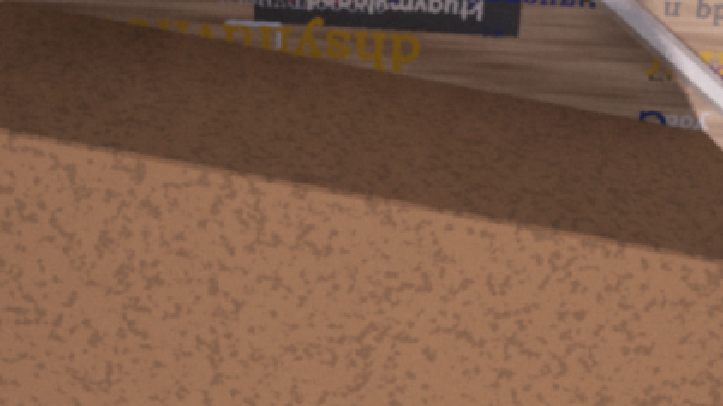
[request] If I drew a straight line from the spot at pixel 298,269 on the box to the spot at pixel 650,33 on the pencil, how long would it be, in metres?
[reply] 0.133 m
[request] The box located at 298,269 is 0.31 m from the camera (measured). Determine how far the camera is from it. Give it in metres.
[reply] 0.31 m
